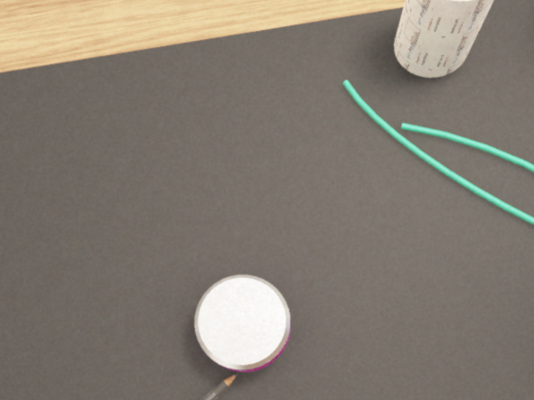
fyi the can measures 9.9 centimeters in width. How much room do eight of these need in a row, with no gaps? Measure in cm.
That would be 79.2 centimeters.
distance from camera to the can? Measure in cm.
That's 61.1 centimeters.
